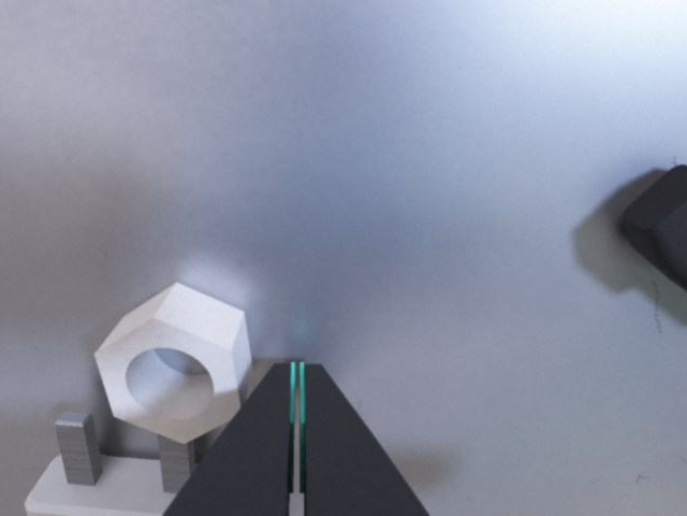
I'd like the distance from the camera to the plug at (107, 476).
10.5 centimetres
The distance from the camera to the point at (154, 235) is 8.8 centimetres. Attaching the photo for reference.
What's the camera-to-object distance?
8.8 centimetres
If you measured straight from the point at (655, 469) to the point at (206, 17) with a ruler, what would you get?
13.3 centimetres
